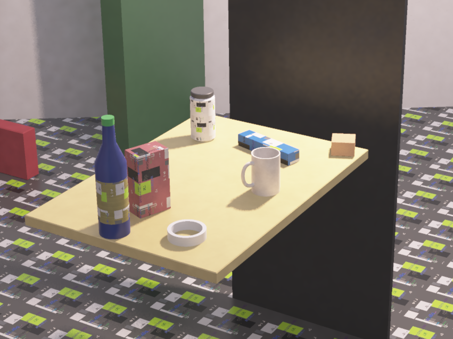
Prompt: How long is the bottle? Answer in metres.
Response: 0.31

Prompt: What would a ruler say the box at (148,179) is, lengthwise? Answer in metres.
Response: 0.18

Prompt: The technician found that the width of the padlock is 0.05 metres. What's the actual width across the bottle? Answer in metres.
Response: 0.07

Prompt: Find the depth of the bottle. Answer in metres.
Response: 2.57

